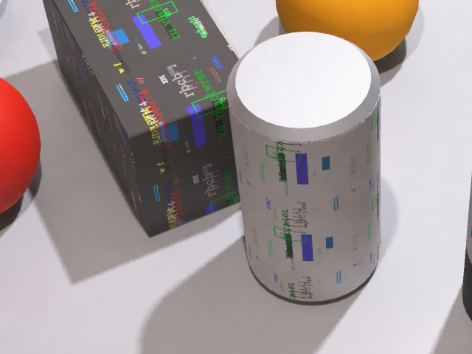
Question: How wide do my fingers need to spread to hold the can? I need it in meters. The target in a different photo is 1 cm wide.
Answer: 0.064 m

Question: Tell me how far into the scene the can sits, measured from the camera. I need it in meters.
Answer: 0.546 m

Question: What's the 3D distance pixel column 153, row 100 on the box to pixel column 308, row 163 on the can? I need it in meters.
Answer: 0.104 m

